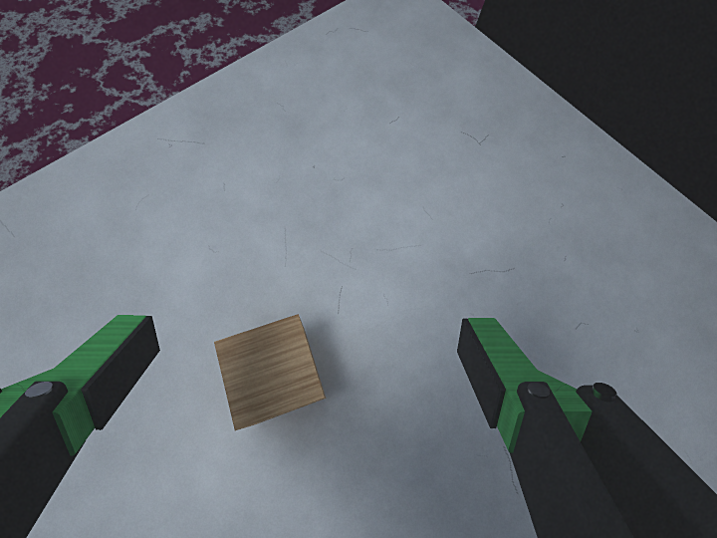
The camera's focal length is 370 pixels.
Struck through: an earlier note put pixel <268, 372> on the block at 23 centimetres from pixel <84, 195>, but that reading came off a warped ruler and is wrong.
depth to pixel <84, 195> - 24.7 centimetres.
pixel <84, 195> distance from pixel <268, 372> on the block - 18.2 centimetres.
